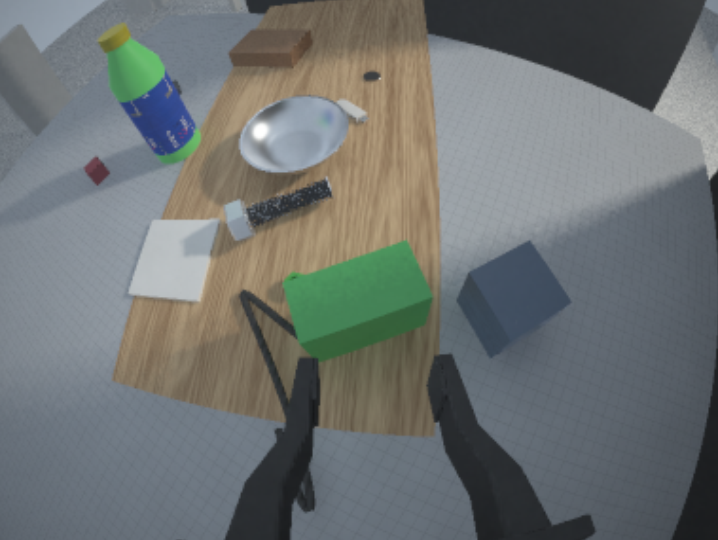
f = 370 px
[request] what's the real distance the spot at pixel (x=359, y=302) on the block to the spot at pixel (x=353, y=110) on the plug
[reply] about 0.229 metres
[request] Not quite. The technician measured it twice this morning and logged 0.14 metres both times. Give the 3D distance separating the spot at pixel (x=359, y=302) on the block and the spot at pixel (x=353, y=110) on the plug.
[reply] 0.14 metres
